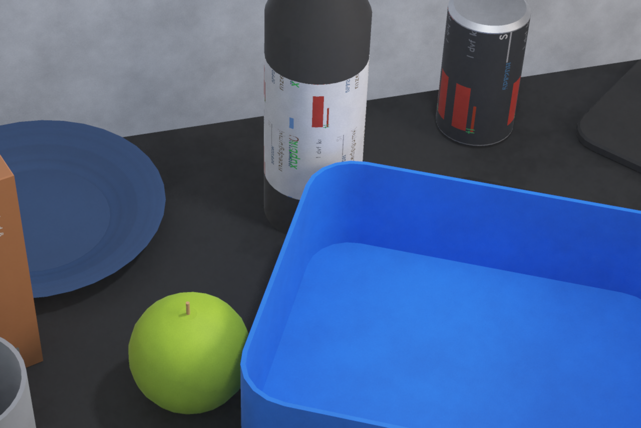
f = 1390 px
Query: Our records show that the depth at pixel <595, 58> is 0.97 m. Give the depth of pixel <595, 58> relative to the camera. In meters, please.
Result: 0.97 m.
